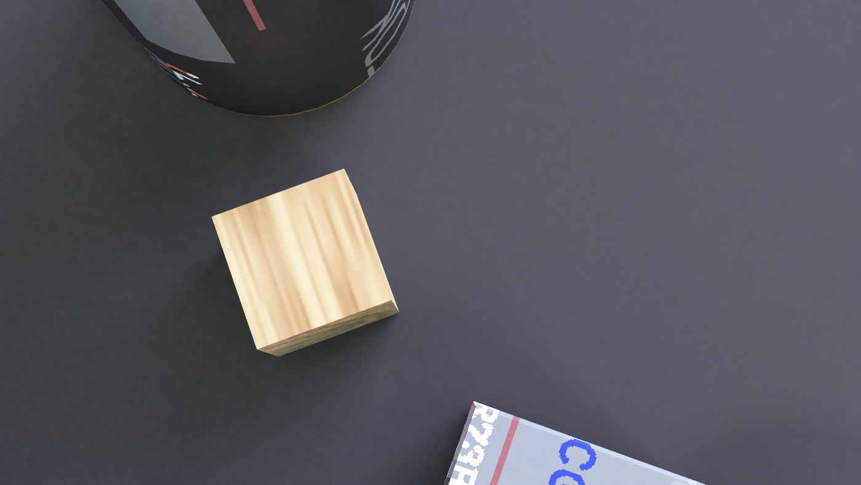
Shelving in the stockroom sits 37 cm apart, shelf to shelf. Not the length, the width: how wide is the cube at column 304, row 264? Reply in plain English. I'd put it at 2.9 cm.
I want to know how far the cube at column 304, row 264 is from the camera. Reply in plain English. The camera is 24.6 cm from the cube at column 304, row 264.
